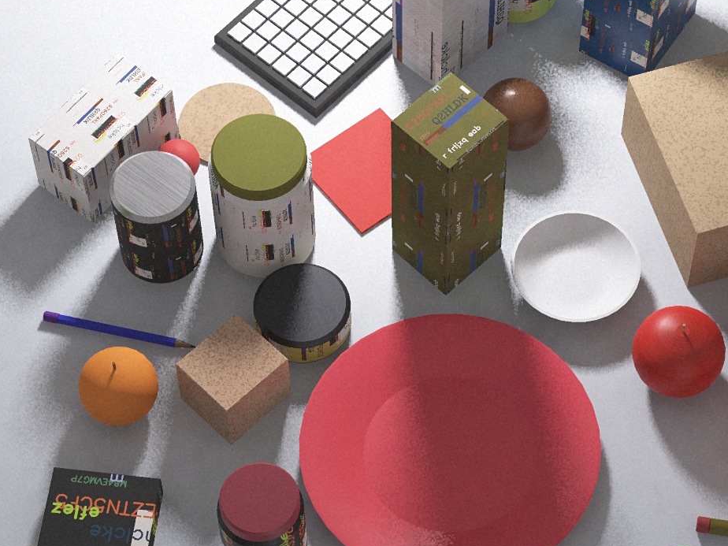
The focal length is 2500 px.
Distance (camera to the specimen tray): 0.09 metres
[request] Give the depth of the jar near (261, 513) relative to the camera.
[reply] 1.99 metres
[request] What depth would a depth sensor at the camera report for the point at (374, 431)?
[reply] 2.14 metres
